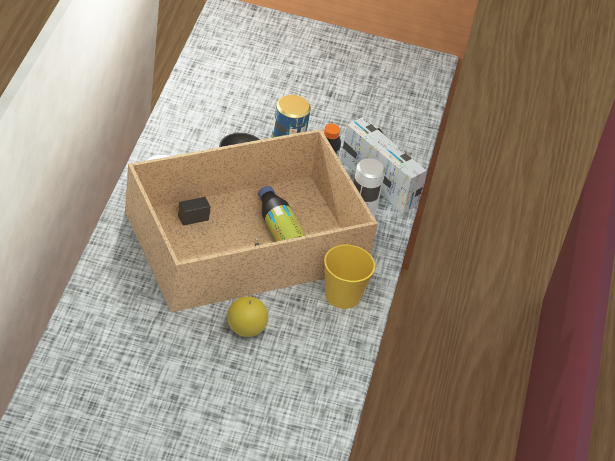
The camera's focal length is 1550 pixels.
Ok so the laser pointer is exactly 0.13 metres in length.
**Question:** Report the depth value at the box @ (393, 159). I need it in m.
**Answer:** 2.92

